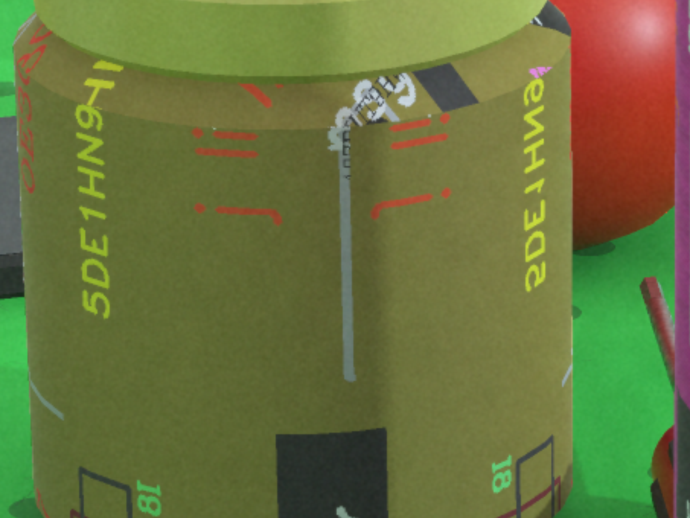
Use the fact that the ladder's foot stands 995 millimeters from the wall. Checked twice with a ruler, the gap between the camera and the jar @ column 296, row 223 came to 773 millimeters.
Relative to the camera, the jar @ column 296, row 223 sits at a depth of 773 millimeters.
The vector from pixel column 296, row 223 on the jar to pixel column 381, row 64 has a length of 27 millimeters.
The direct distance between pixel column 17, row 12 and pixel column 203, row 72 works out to 320 millimeters.
